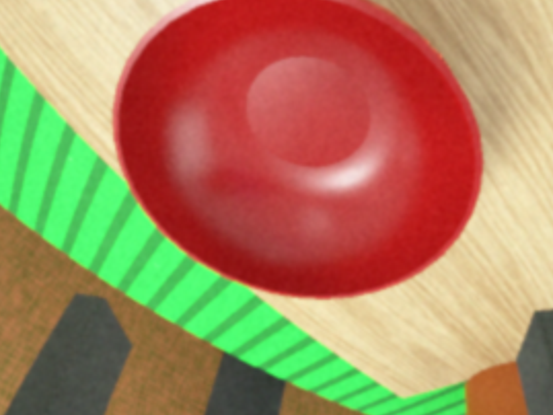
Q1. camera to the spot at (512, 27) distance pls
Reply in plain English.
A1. The spot at (512, 27) is at a depth of 17.1 cm.

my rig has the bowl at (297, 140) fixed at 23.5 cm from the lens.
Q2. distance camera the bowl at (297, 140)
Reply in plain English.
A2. Along the camera's viewing axis, the bowl at (297, 140) is 23.5 cm out.

